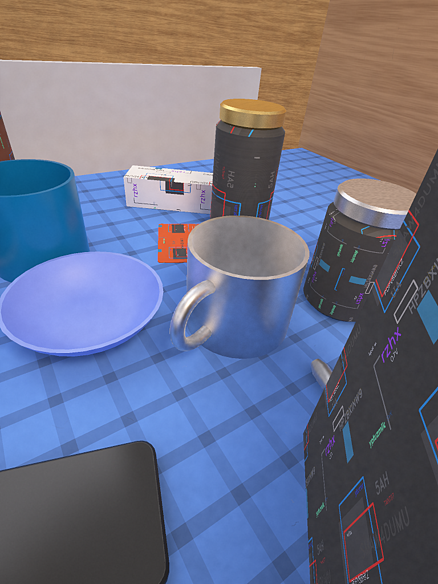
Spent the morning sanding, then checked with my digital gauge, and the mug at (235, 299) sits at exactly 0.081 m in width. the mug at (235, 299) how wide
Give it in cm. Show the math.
Physical size = 8.1 cm (given)
There's nothing to calculate: the width is 8.1 cm.
